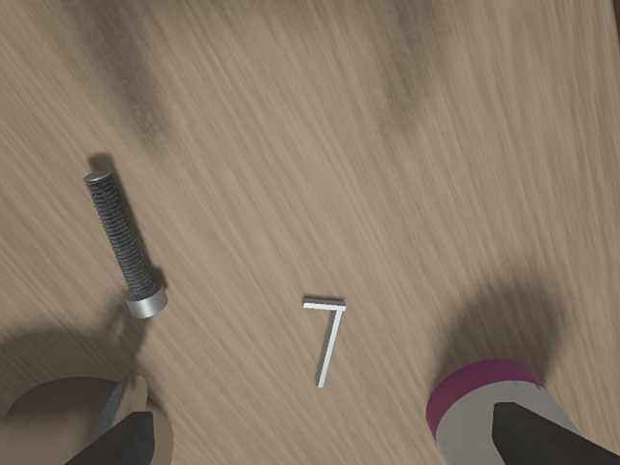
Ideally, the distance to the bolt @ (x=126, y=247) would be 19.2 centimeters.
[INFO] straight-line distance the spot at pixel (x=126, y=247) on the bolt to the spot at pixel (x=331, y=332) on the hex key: 9.6 centimeters
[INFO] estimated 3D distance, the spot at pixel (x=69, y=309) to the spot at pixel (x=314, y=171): 11.8 centimeters
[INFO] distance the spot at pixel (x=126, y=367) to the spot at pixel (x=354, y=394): 11 centimeters
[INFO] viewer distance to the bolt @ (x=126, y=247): 17.7 centimeters
